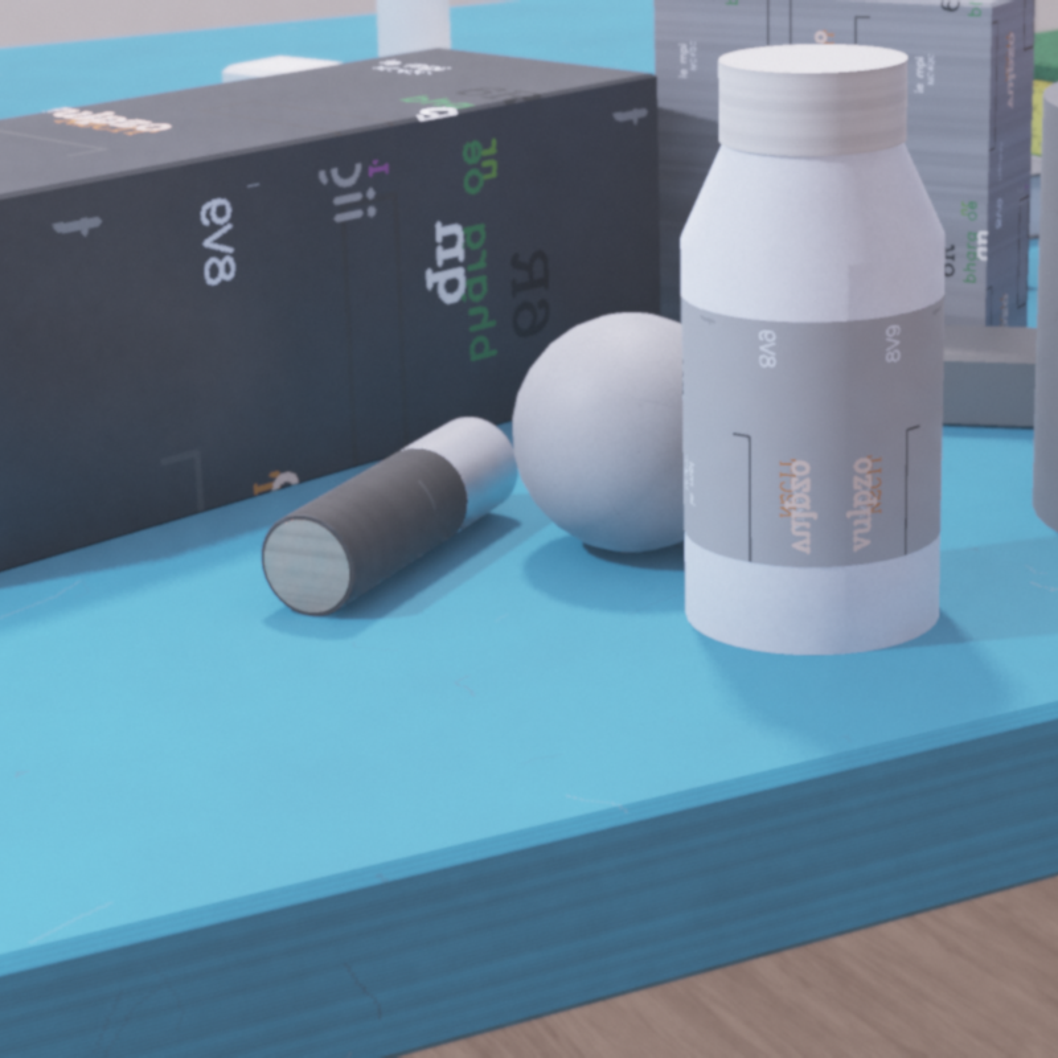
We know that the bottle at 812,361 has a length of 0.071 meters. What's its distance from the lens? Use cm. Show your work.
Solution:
True size = 7.1 cm, as given
Opposite edges: (813, 45), (813, 653)
Size in pixels = 653 - 45 = 608 px
Focal length ≈ 2820 px
Distance = focal length · true size / size in pixels = 2820 · 7.1 / 608 = 32.9 cm
